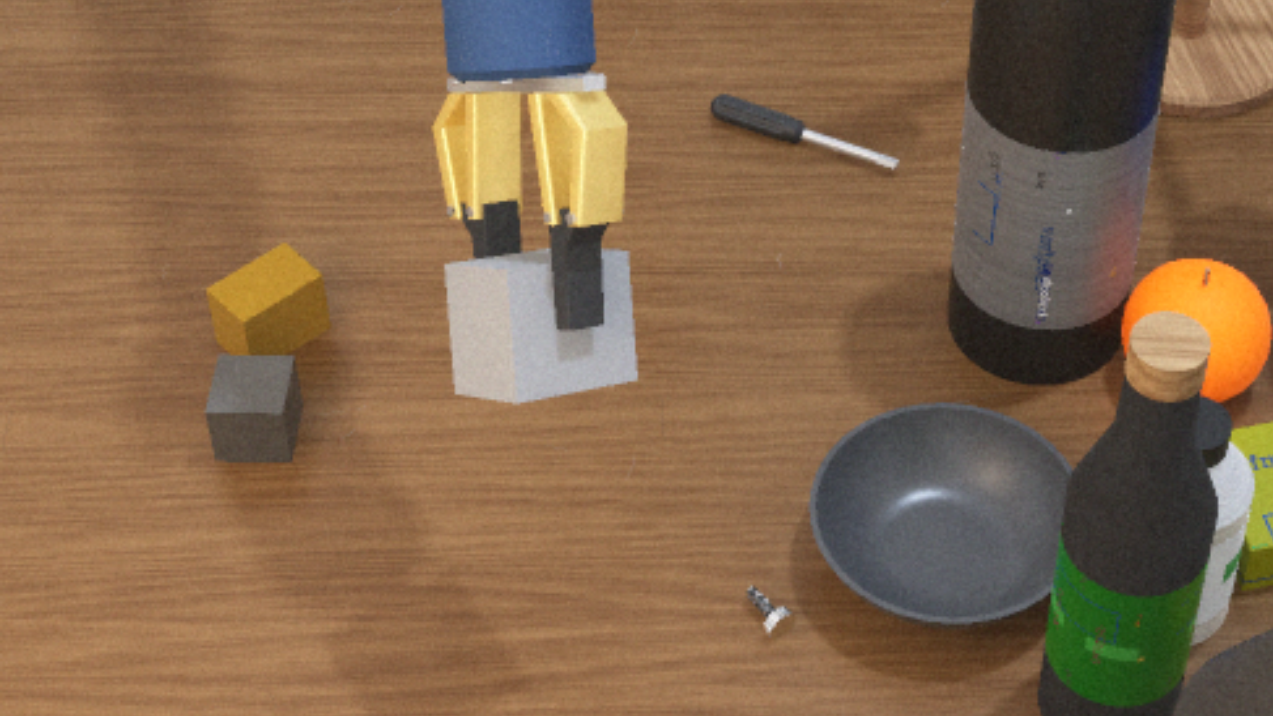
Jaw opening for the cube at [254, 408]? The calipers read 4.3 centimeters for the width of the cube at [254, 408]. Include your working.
Actual size: about 4.3 cm (as stated)
There's nothing to calculate: the width is 4.3 cm.
